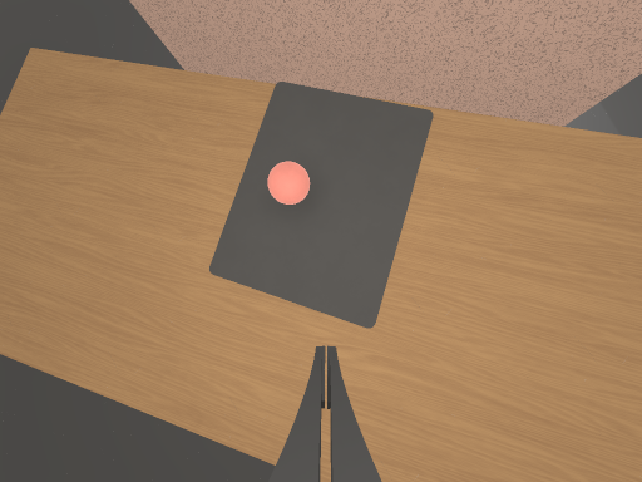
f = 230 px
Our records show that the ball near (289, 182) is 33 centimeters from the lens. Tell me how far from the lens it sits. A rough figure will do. I'll go with the given 33 centimeters.
